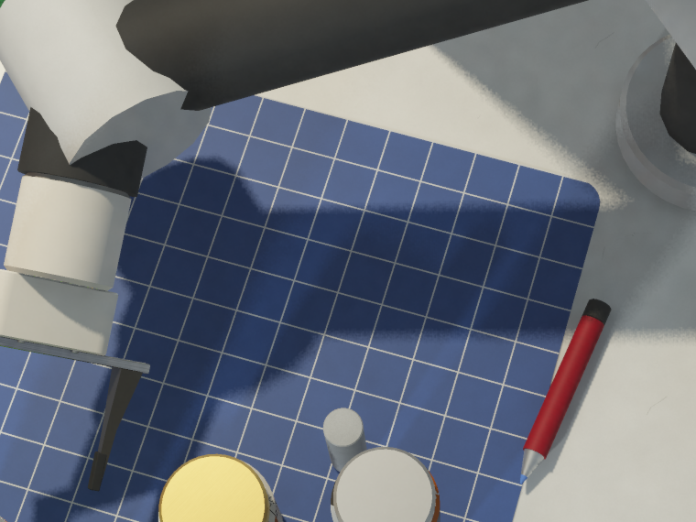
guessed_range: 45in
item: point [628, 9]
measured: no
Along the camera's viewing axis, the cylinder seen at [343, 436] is 43in out.
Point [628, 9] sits 50in from the camera.
